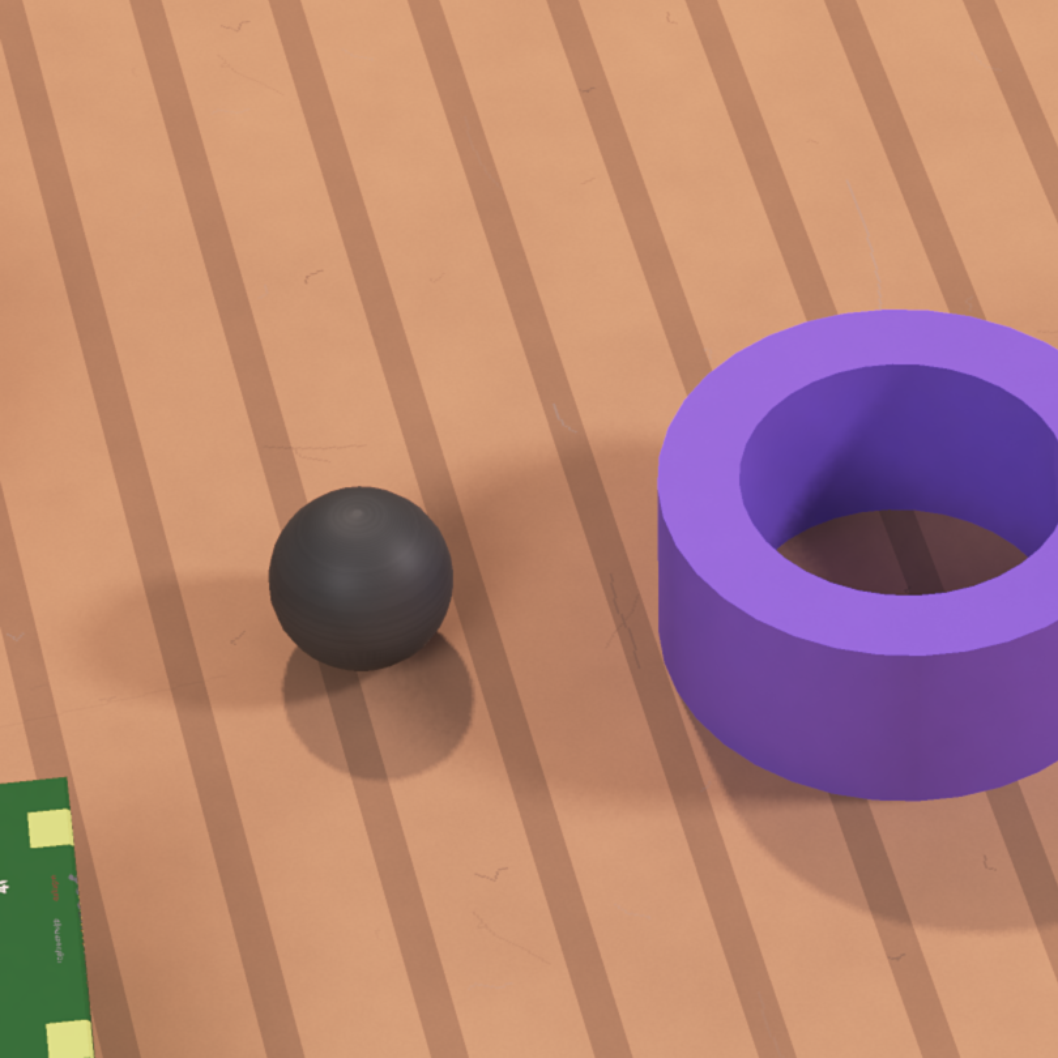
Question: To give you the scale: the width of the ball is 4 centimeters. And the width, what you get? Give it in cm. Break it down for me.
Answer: Actual span = 4.0 cm (given)
There's nothing to calculate: the width is 4.0 cm.
